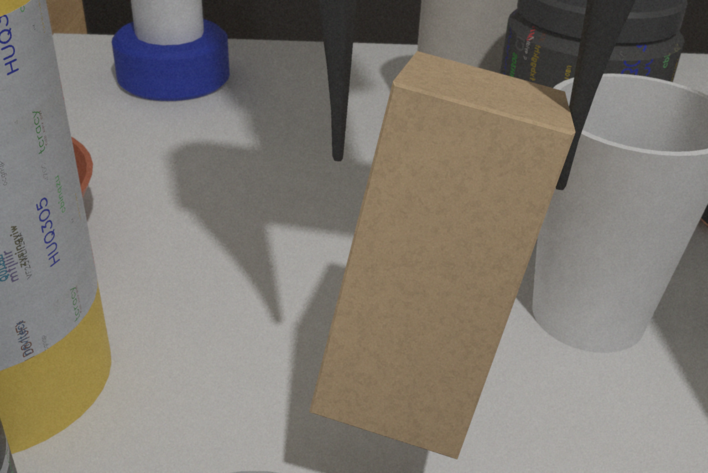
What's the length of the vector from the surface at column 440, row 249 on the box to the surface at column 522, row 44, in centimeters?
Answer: 19.4
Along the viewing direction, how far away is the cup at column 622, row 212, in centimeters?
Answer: 29.3
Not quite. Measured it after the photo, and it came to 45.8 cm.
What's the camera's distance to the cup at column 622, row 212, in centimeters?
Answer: 45.8
